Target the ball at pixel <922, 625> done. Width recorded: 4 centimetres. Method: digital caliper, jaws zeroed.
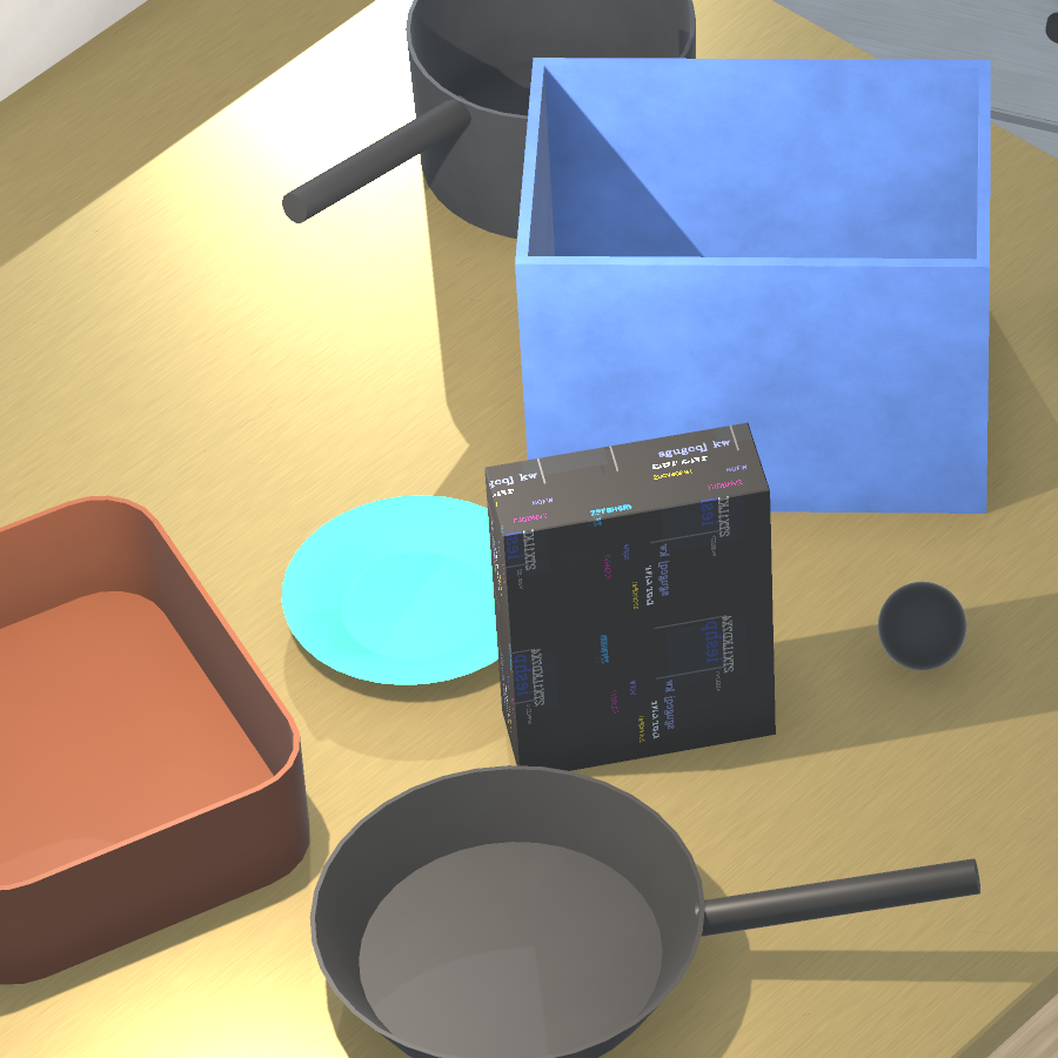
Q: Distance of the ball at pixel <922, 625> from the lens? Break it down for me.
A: Actual size = 4.0 cm (given)
Edge pixels: (878, 625), (965, 625)
Apparent size = 965 − 878 = 87 px
Focal length ≈ 5830 px
Depth = focal length × actual size ÷ apparent size = 5830 × 4.0 ÷ 87 = 268.0 cm
